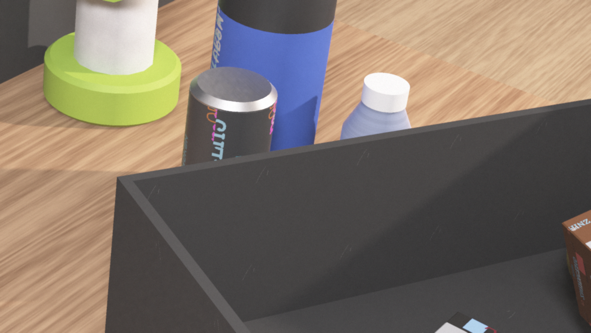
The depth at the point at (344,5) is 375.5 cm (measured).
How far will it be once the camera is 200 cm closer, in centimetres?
175.5
